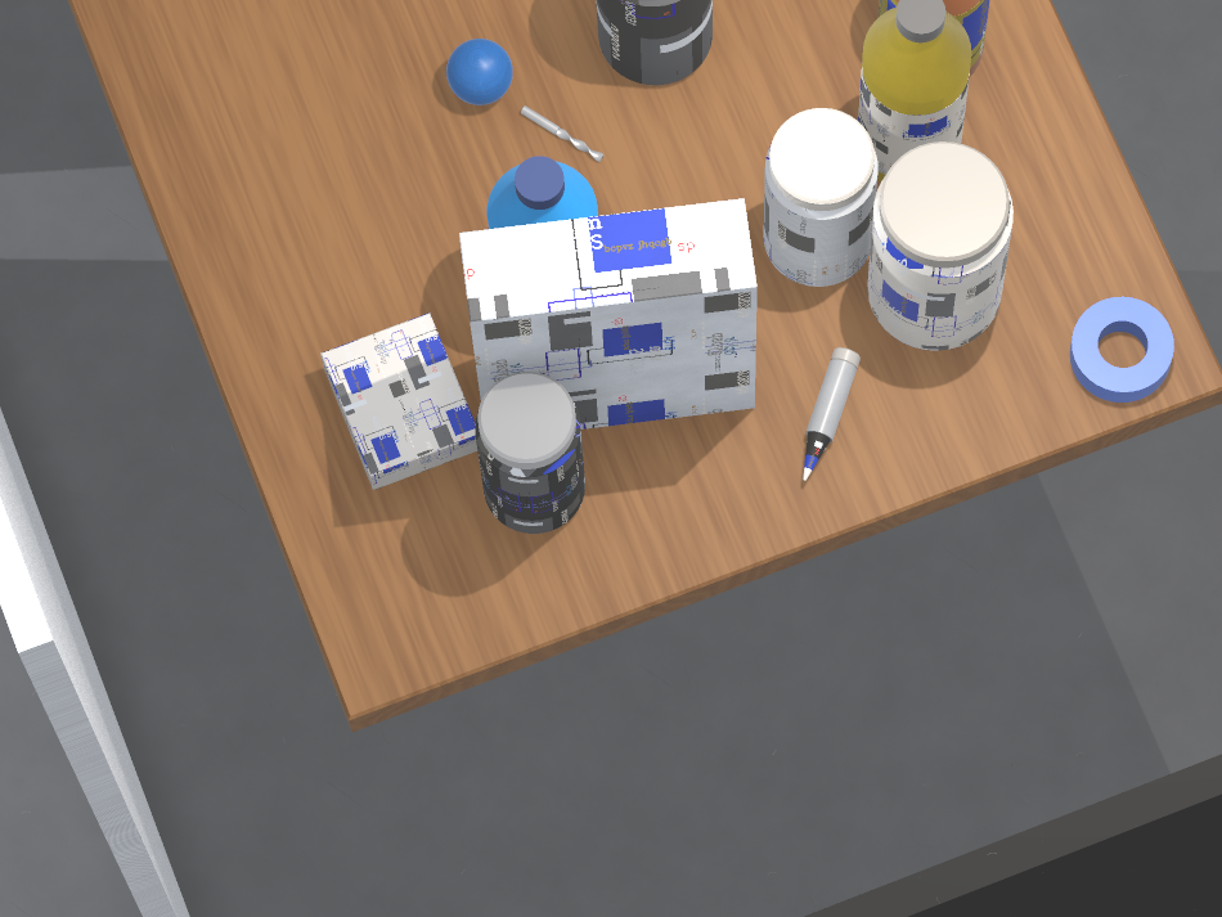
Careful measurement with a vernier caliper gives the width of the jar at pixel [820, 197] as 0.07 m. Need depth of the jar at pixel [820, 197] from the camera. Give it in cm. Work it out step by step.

Real size = 7.0 cm, as given
Opposite edges: (765, 194), (874, 200)
Size in the image = √((874 - 765)² + (200 - 194)²) = 109 px
Focal length ≈ 4720 px
Depth = focal length × real size / size in the image = 4720 × 7.0 / 109 = 303.1 cm
